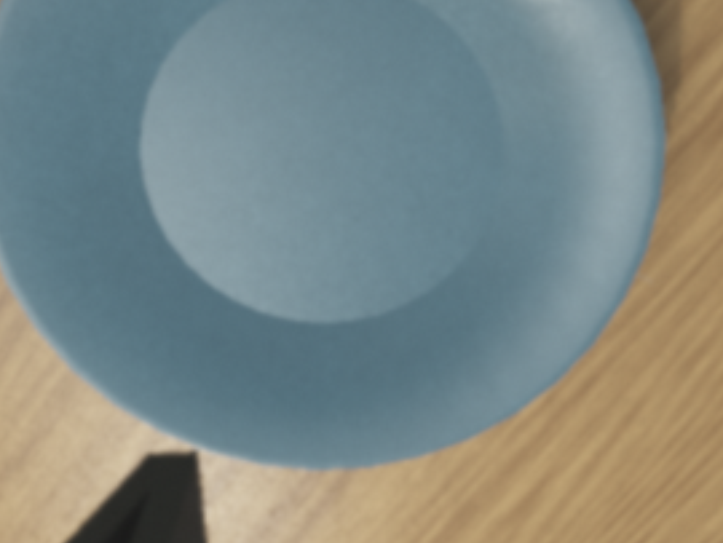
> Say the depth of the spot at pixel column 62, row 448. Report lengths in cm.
29.5 cm
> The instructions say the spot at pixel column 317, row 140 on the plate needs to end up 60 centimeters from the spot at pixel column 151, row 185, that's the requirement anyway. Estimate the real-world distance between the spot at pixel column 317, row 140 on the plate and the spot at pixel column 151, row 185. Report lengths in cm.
4.2 cm
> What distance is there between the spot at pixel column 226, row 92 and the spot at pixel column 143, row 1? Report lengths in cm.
2.8 cm
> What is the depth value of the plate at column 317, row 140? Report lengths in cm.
25.6 cm
